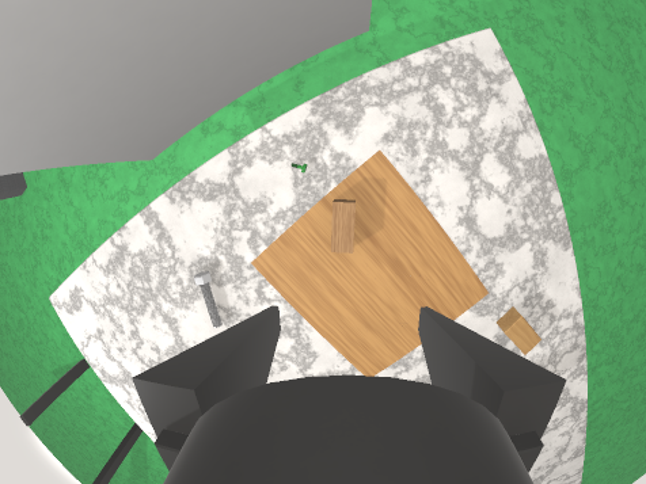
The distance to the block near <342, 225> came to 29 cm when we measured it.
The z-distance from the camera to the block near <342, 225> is 29 cm.
